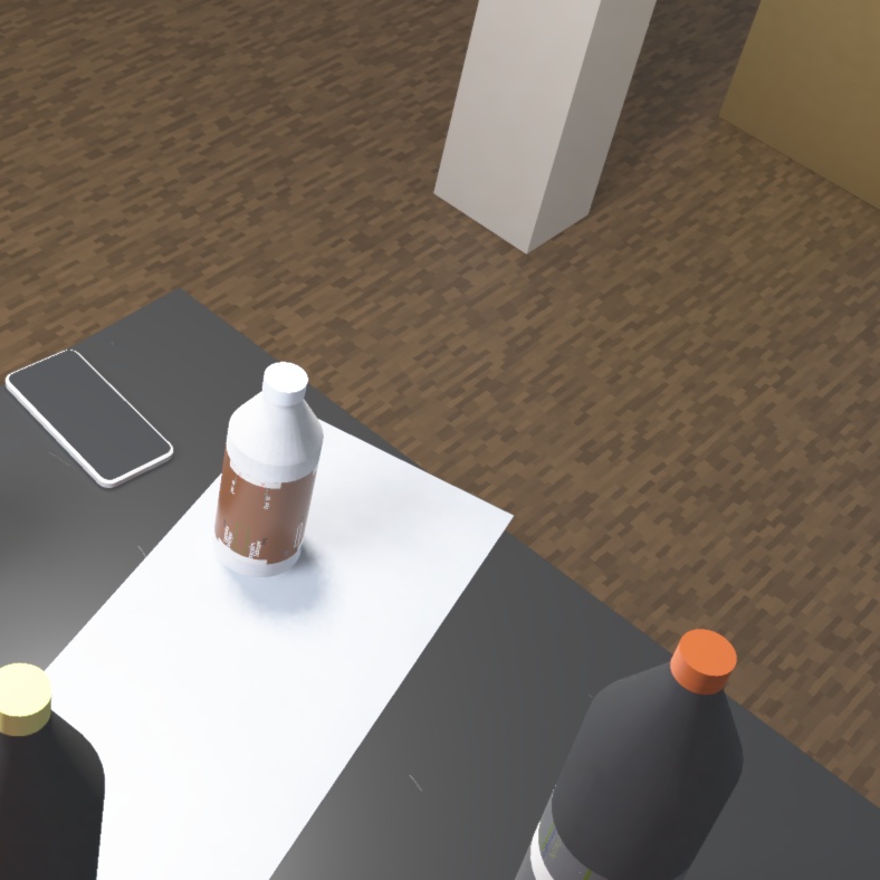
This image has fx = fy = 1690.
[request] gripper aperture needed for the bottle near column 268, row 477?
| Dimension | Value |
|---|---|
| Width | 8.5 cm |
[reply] 8.5 cm.
